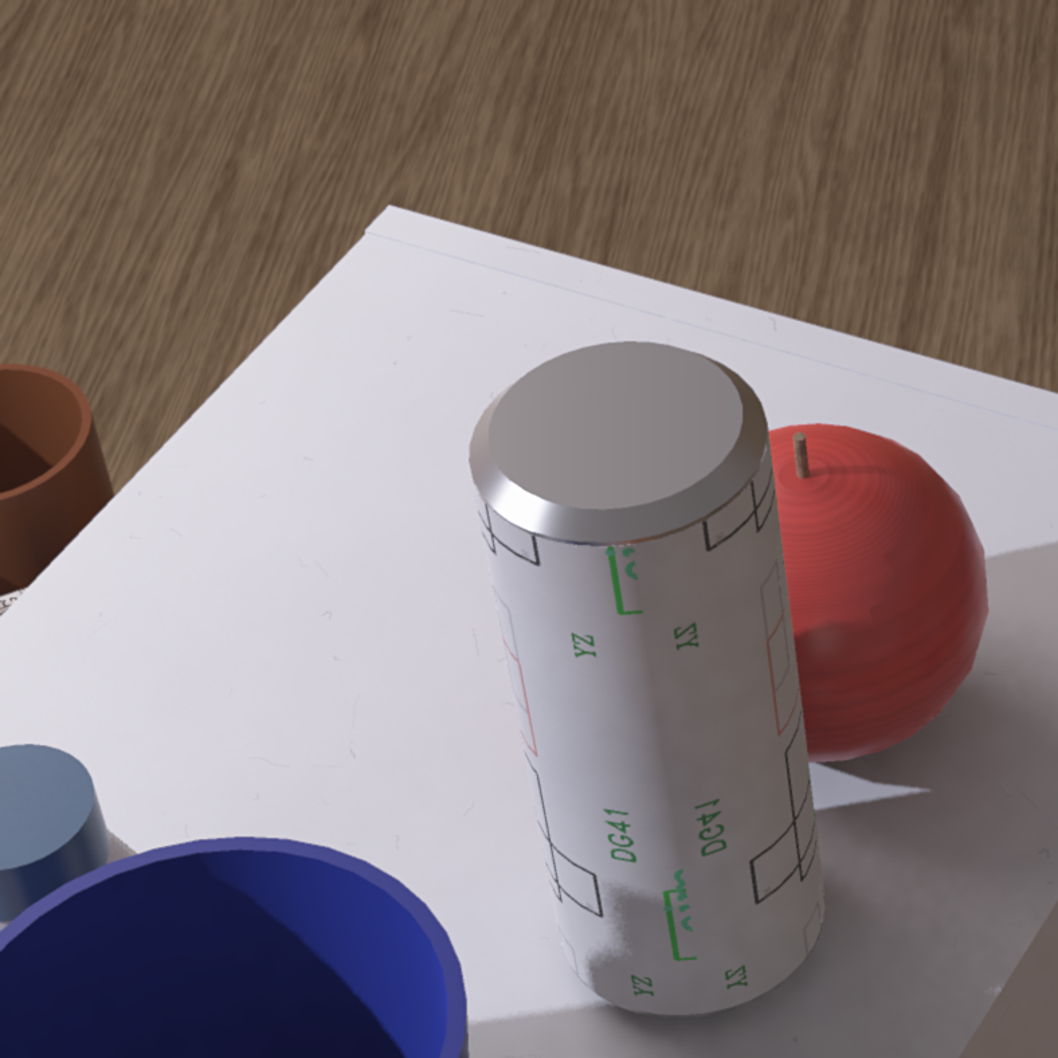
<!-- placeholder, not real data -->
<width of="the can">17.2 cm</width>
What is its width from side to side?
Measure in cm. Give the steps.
Depth ≈ 69.6 cm
Opposite edges: (516, 706), (794, 652)
Size in the image = sqrt((794 - 516)^2 + (706 - 652)^2) = 283 px
Focal length ≈ 3810 px
Actual size = depth * size in the image / focal length = 69.6 * 283 / 3810 = 5.2 cm
